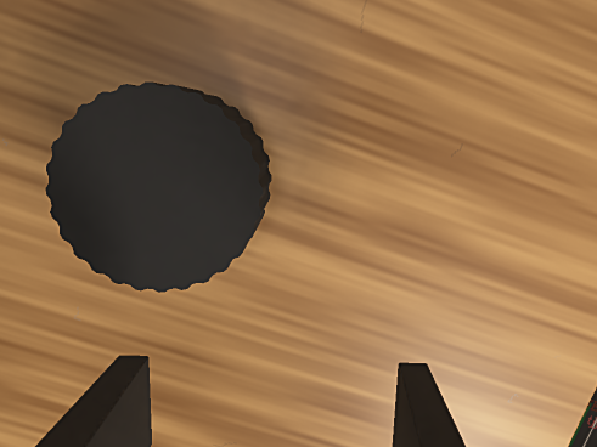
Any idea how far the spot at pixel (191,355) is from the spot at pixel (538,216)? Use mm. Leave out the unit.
127
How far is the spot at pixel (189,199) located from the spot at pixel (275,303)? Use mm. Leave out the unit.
52
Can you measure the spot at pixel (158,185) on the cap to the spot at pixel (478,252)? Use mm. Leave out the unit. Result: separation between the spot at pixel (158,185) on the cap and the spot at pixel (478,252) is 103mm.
103
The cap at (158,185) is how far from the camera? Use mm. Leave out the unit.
128
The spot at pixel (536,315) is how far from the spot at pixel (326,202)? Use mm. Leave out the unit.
83
